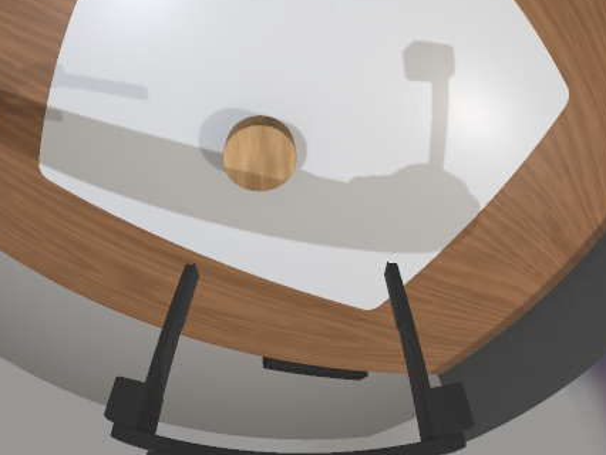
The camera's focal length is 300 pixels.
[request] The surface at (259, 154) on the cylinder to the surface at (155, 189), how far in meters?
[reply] Approx. 0.117 m.
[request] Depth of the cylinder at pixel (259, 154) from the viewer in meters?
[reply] Approx. 0.232 m.
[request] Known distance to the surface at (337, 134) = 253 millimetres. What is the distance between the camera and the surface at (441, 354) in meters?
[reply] Approx. 0.621 m.
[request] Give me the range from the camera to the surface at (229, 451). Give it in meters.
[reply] Approx. 0.077 m.
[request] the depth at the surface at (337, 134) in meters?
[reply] 0.253 m.
